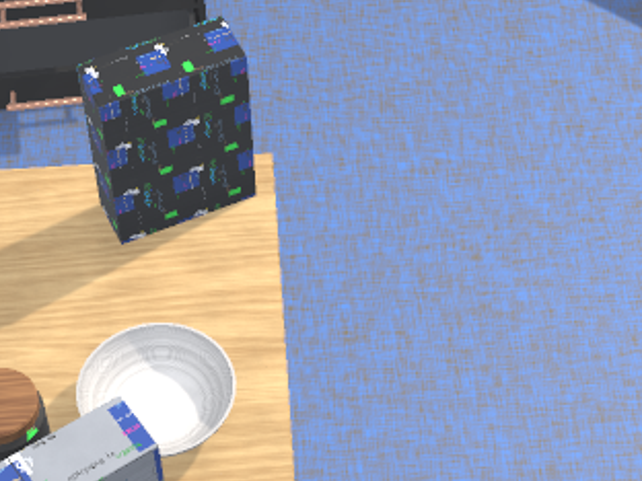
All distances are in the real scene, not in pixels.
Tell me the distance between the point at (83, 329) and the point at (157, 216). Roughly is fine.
It comes to 14 centimetres.
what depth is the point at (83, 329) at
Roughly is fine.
It's roughly 186 centimetres from the lens.
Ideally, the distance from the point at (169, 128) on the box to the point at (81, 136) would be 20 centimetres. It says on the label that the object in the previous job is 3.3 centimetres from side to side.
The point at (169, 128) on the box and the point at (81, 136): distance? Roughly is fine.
Looks like 119 centimetres.
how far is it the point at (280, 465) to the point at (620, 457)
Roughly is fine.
I get 97 centimetres.
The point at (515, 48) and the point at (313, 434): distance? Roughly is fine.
About 80 centimetres apart.
